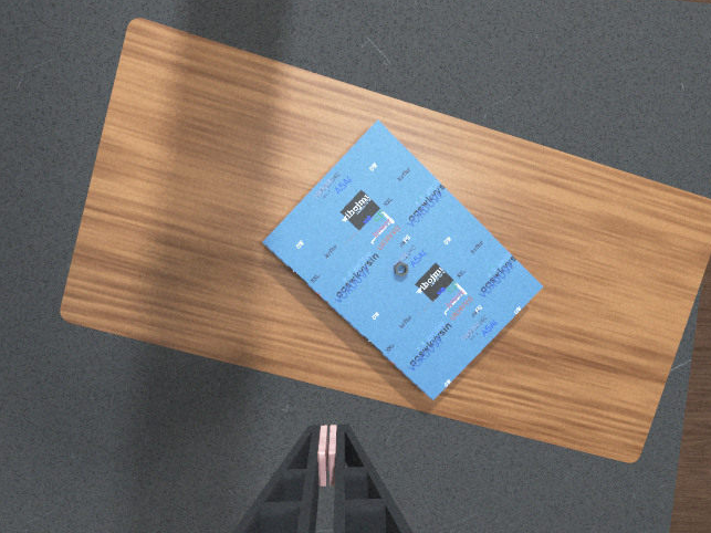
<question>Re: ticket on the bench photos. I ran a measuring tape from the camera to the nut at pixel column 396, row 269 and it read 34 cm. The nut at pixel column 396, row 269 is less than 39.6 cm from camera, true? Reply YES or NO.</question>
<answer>YES</answer>
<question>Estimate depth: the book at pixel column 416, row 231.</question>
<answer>34.4 cm</answer>
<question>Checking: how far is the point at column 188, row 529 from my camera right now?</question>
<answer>37.5 cm</answer>
